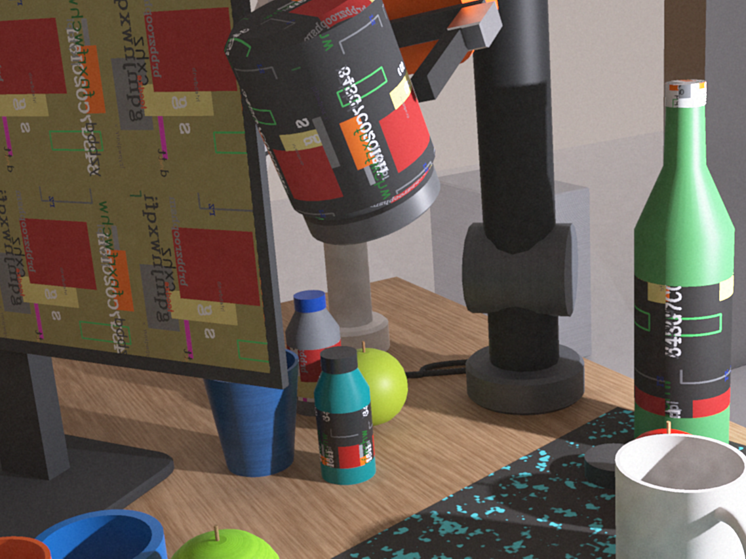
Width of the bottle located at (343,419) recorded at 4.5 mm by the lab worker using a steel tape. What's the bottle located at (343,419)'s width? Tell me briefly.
4.5 mm can't be right. It looks like about 4.5 centimeters.
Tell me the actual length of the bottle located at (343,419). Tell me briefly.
Estimated 11.4 centimeters.
